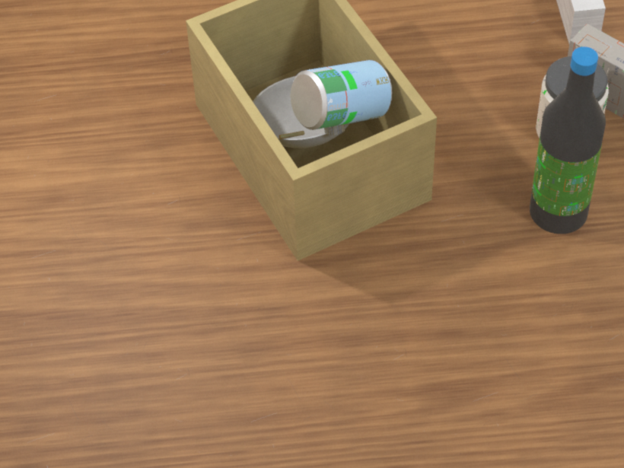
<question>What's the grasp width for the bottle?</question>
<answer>~0.07 m</answer>
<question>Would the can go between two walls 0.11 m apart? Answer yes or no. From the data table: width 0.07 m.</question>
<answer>yes</answer>
